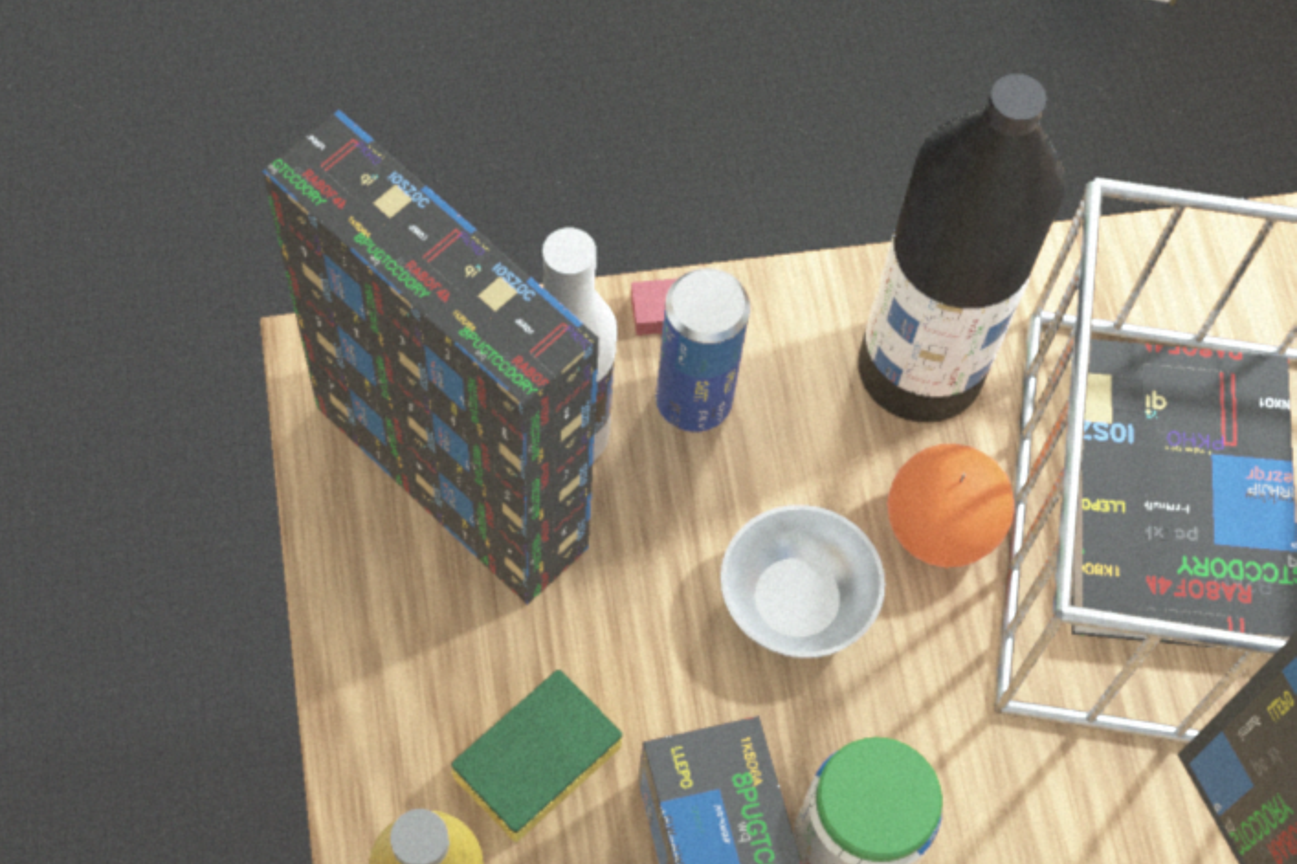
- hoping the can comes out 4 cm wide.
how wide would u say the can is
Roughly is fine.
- about 5 cm
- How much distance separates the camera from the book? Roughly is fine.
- about 132 cm
